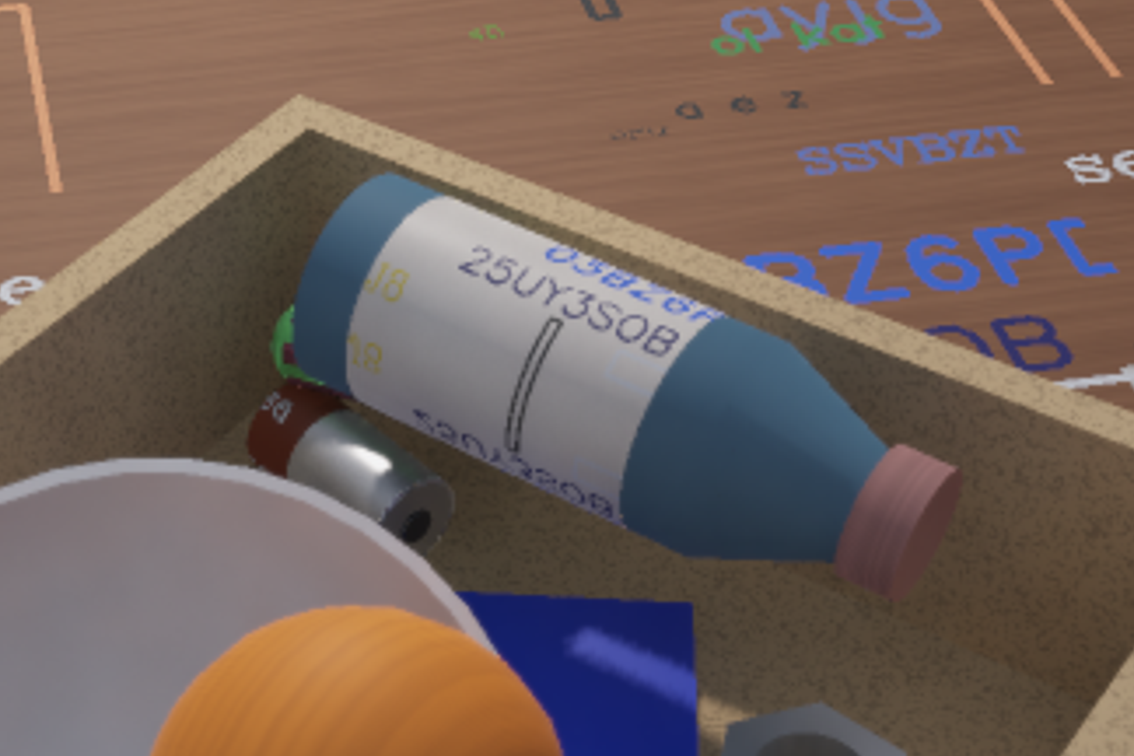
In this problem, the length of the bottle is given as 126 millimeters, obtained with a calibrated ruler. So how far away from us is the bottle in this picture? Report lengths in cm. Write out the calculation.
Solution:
Physical size ≈ 12.6 cm (as stated)
Endpoints: (311, 262), (939, 537)
Apparent size = √((939 - 311)² + (537 - 262)²) = 686 px
Focal length ≈ 2320 px
Distance = focal length · physical size / apparent size = 2320 · 12.6 / 686 = 42.6 cm
